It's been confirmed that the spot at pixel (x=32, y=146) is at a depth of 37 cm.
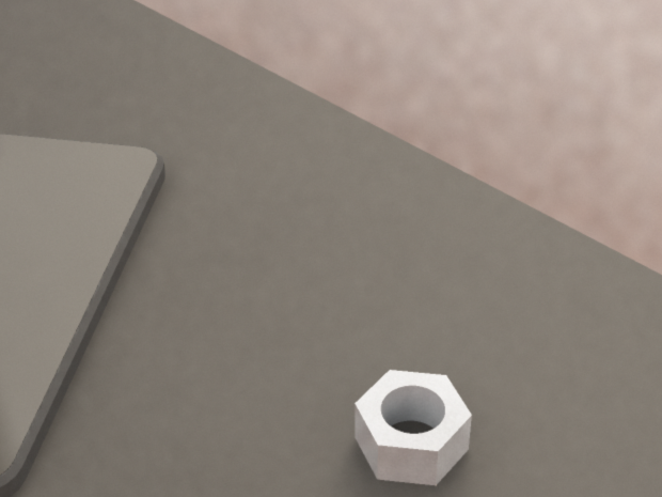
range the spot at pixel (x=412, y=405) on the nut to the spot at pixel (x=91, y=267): 9.8 cm
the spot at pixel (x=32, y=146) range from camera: 37 cm
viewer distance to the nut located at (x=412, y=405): 28.9 cm
